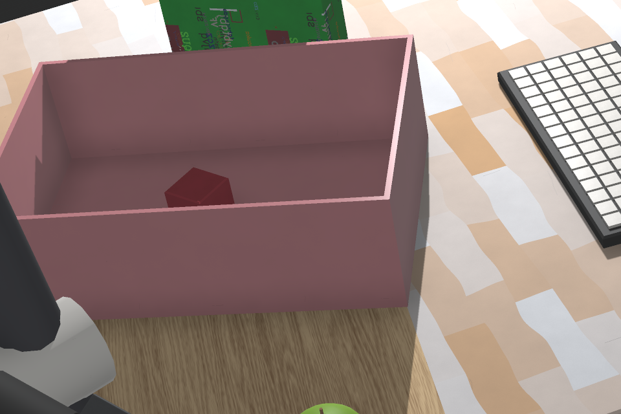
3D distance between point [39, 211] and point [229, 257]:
0.27 m
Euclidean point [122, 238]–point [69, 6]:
0.63 m
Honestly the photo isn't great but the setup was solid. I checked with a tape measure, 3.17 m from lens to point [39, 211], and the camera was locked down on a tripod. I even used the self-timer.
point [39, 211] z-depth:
3.17 m
